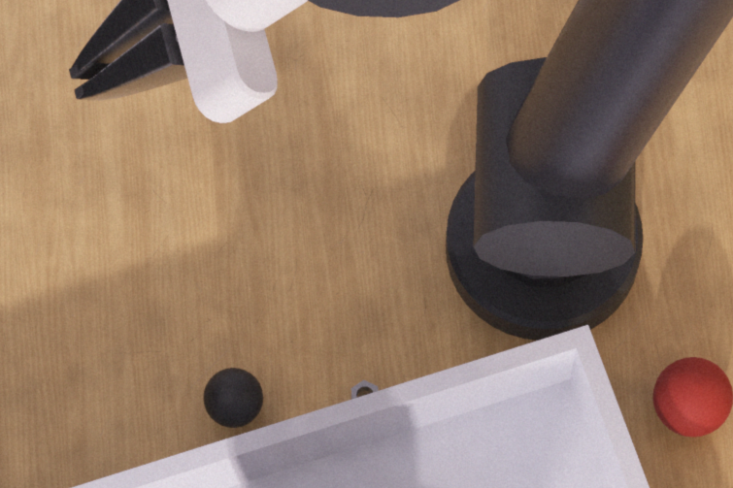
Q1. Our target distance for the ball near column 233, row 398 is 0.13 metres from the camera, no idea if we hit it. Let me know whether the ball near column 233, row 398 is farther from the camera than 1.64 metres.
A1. Yes

